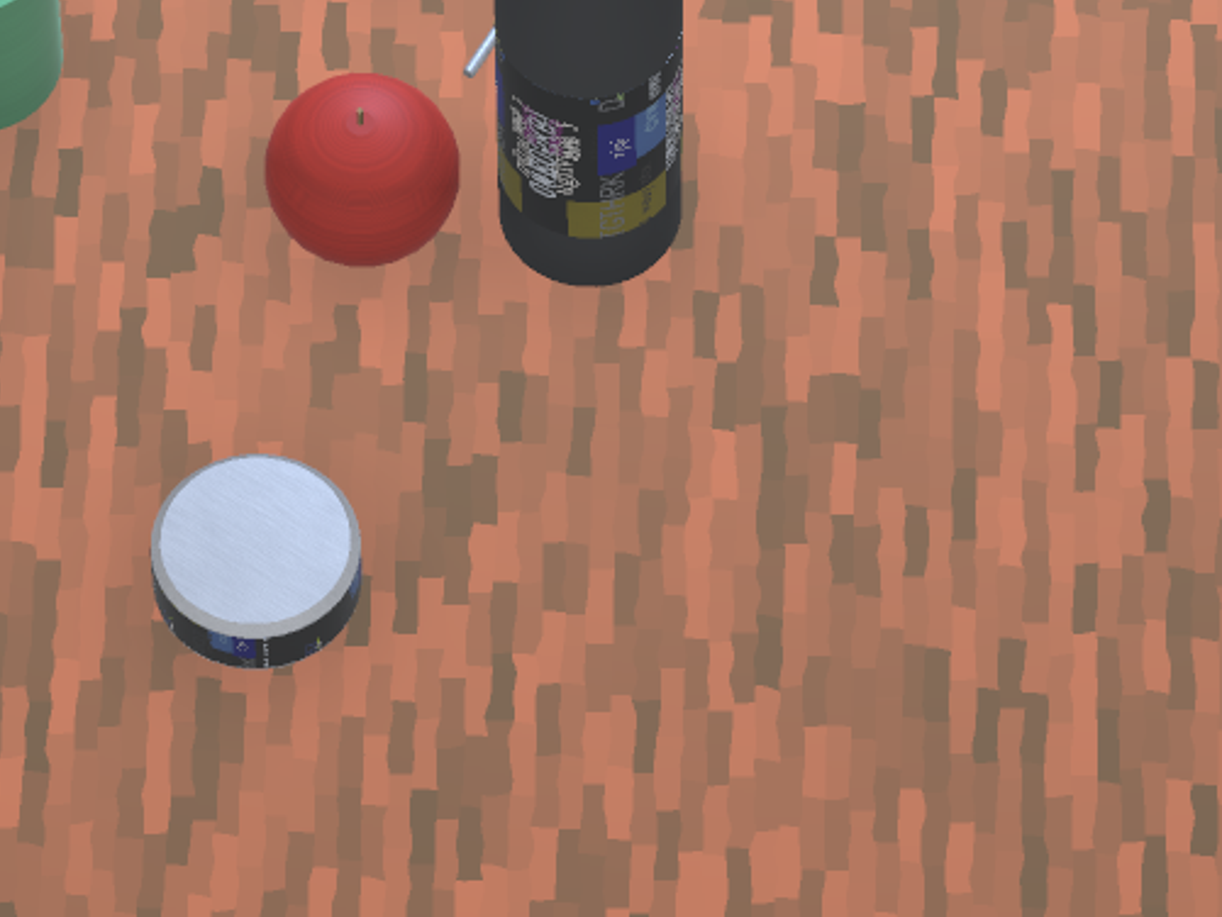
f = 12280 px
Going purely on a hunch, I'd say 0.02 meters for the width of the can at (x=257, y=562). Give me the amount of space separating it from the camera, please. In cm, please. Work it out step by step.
Real span ≈ 8.4 cm
Endpoints: (152, 560), (359, 560)
Span in pixels = 359 - 152 = 207 px
Depth = focal length · real span / span in pixels = 12280 · 8.4 / 207 = 498.3 cm
